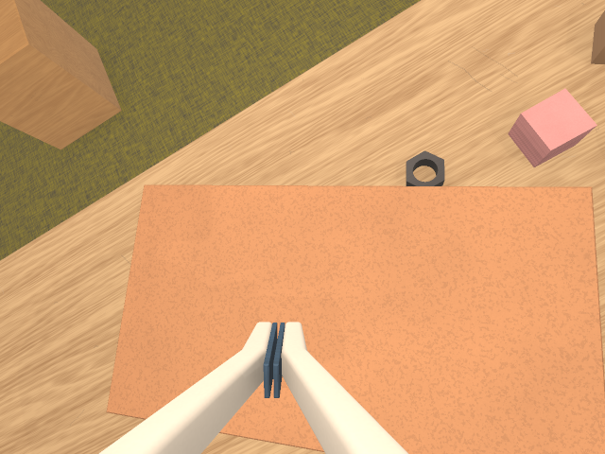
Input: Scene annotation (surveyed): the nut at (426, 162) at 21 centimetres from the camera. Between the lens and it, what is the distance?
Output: 21 centimetres.
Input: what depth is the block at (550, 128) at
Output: 18 centimetres.
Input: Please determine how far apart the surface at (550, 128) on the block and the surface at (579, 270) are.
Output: 9 centimetres.
